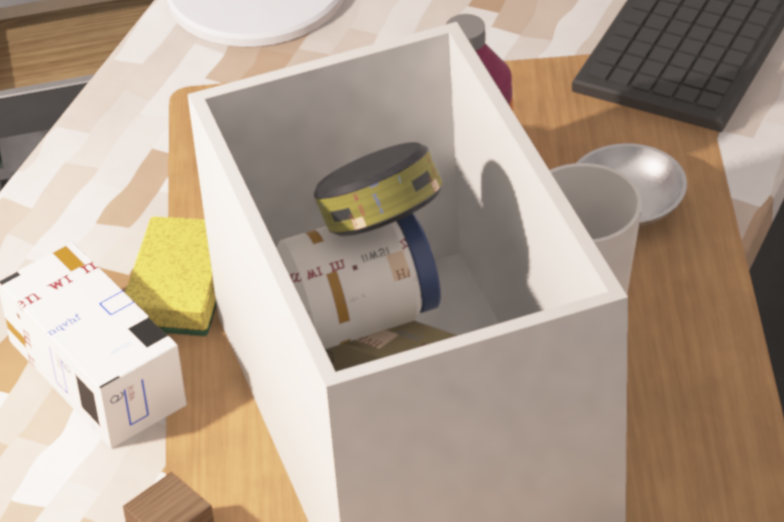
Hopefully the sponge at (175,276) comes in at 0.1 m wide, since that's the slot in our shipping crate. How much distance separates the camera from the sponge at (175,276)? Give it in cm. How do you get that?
Actual span ~ 6.3 cm
Endpoints: (131, 272), (212, 278)
Span in the image = sqrt((212 - 131)**2 + (278 - 272)**2) = 81 px
Focal length ~ 2560 px
Distance from the camera = focal length * actual span / span in the image = 2560 * 6.3 / 81 = 199.1 cm
